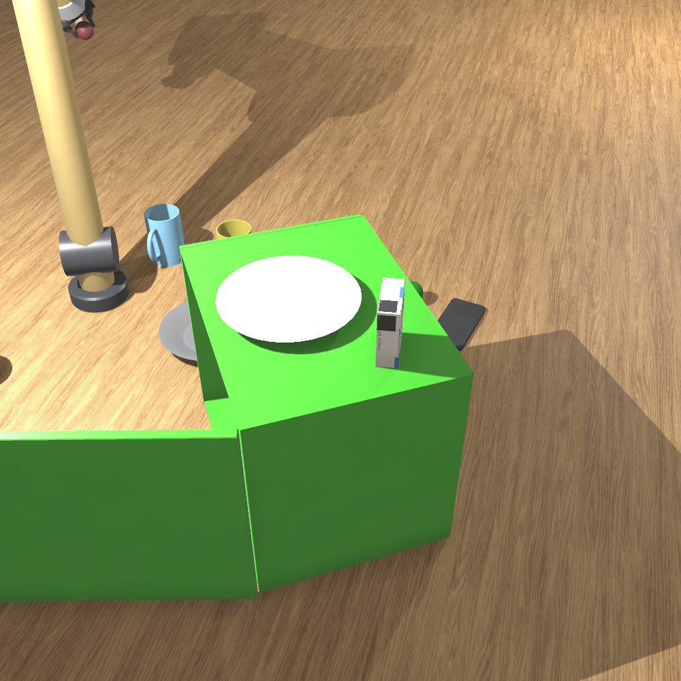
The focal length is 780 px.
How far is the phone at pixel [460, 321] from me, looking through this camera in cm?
151.6 cm
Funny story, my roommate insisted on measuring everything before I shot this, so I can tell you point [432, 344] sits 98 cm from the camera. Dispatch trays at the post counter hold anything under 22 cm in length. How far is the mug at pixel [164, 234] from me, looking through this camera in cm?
162.5 cm
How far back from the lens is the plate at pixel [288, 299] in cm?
104.6 cm
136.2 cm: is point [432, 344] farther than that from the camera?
no
